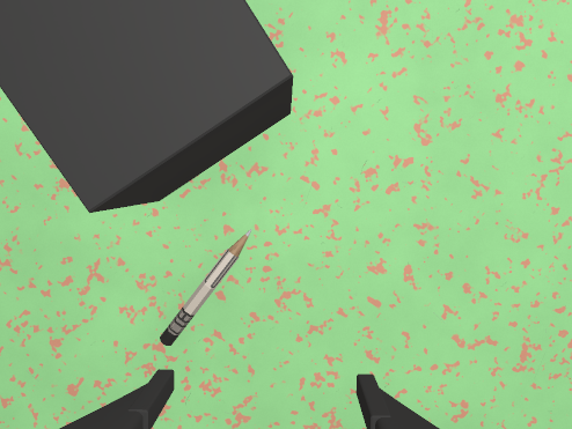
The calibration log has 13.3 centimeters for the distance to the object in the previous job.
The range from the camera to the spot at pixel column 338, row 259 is 23 centimeters.
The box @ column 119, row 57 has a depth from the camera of 14 centimeters.
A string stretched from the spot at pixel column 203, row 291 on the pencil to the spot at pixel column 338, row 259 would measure 8.2 centimeters.
